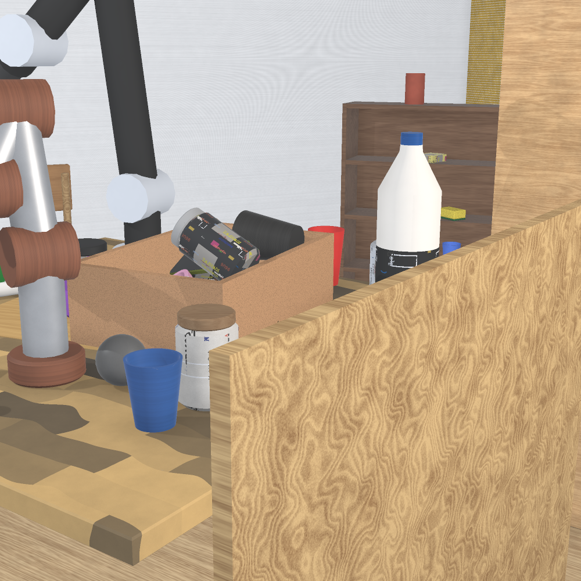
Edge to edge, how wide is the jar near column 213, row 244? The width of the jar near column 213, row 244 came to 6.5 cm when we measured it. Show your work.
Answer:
Actual size ≈ 6.5 cm, as given
So the width is 6.5 cm.
